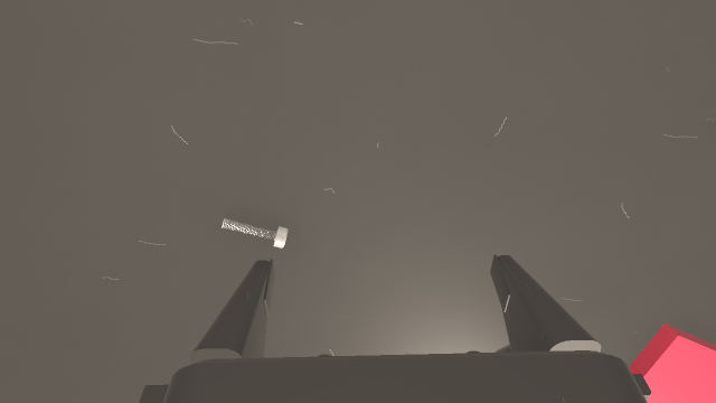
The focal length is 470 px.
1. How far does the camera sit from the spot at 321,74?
About 0.159 m.
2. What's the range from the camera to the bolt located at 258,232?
About 0.172 m.
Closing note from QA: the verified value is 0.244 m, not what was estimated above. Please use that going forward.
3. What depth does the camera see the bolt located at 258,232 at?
0.244 m.
